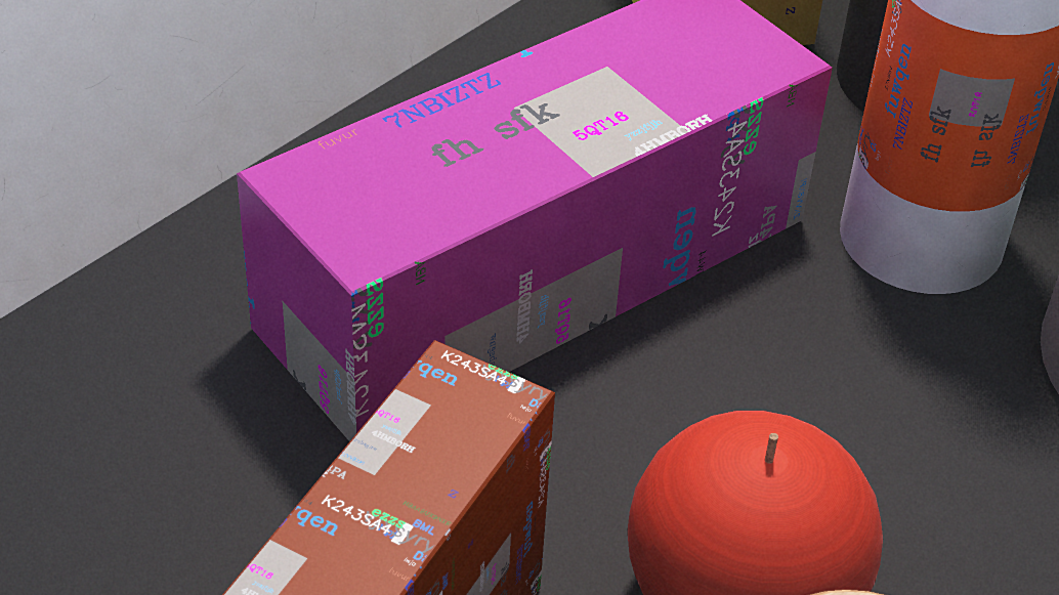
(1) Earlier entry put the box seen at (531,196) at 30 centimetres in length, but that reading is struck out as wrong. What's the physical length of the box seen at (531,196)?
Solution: 21.9 centimetres
